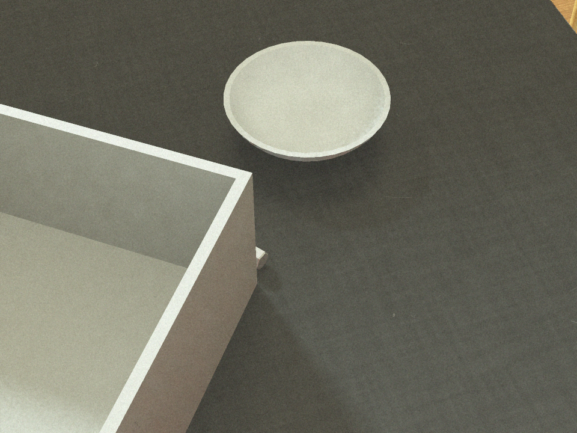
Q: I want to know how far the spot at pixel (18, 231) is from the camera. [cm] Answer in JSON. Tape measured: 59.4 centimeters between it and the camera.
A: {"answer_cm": 59.4}
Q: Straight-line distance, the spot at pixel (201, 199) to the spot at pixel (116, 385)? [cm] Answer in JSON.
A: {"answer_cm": 10.2}
